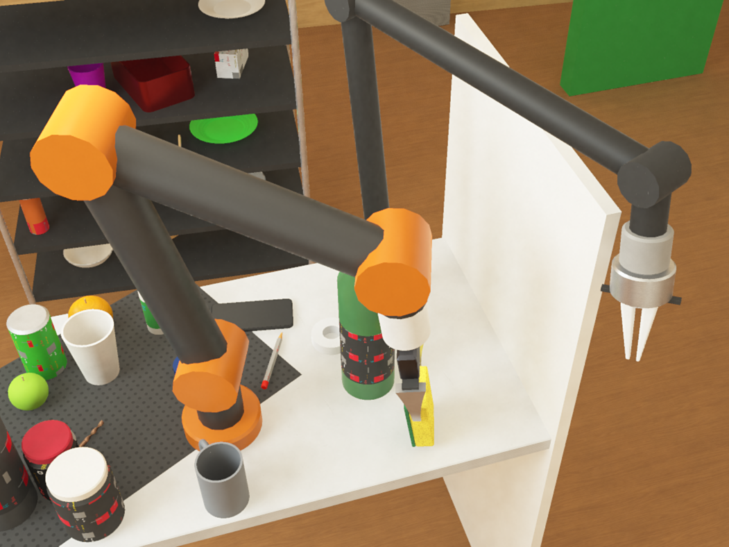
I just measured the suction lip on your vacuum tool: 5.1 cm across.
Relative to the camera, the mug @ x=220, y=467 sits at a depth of 131.4 cm.
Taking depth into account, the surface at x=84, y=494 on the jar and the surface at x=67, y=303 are 151.1 cm apart.
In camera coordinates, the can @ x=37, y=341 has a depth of 141.7 cm.
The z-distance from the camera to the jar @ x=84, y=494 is 119.2 cm.
